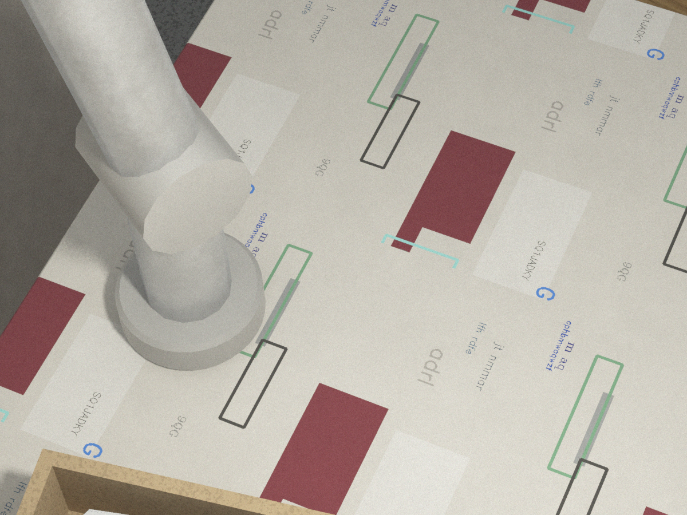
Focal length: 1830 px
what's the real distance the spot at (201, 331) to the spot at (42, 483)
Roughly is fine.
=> 0.18 m
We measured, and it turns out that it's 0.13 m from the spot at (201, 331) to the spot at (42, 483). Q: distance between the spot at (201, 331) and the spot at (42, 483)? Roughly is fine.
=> 0.13 m
